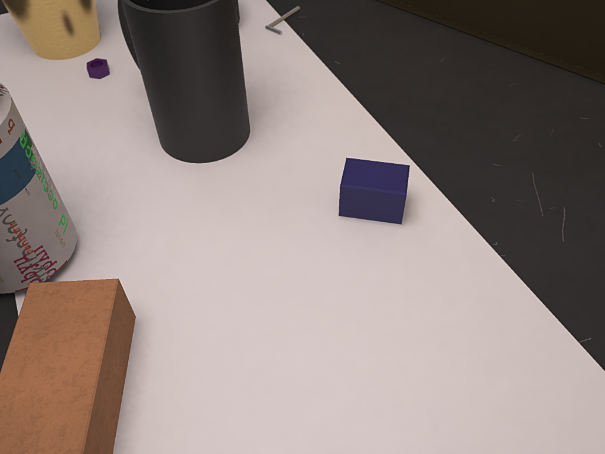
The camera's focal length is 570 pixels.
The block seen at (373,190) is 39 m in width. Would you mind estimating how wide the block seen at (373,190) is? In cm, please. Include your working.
39 m can't be right, so I'll go by the picture.
Distance ≈ 33.0 cm
Endpoints: (340, 186), (406, 194)
Size in the image = √((406 - 340)² + (194 - 186)²) = 66 px
Real size = distance × size in the image / focal length = 33.0 × 66 / 570 = 3.8 cm
